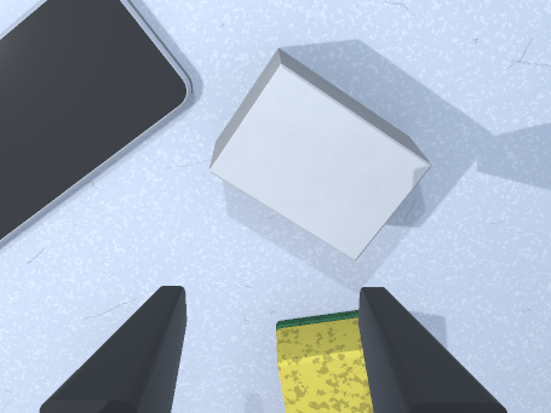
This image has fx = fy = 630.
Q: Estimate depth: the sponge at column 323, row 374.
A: 29.6 centimeters
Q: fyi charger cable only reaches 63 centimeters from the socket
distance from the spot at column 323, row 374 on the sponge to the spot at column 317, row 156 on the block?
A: 10.9 centimeters
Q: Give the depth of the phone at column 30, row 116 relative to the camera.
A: 27.4 centimeters
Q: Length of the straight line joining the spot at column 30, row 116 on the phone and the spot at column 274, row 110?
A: 11.3 centimeters
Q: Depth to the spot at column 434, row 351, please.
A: 12.6 centimeters
